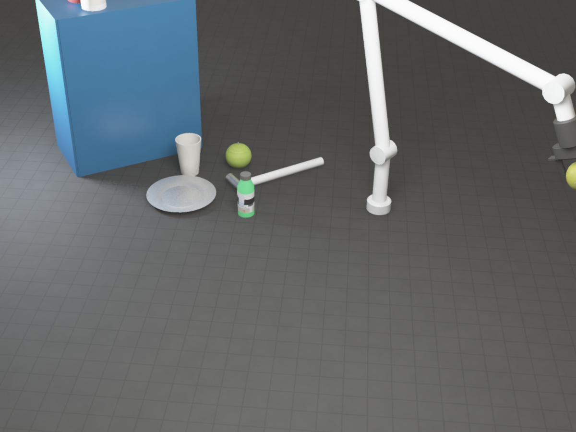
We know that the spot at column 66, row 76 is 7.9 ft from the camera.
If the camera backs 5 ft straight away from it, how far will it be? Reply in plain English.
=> That would be 12.9 ft.
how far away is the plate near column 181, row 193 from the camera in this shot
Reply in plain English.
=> The camera is 8.2 ft from the plate near column 181, row 193.
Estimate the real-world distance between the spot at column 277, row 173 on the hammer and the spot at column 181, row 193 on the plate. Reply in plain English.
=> It comes to 1 ft.
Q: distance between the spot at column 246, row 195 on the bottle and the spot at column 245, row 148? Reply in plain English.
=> Straight line: 0.9 ft.
